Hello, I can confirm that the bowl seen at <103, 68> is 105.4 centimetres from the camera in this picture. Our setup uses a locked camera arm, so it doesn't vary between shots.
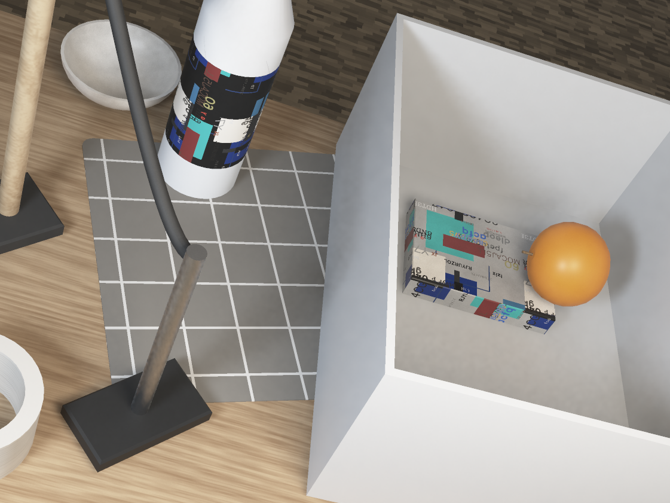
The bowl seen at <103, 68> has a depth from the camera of 105.4 centimetres.
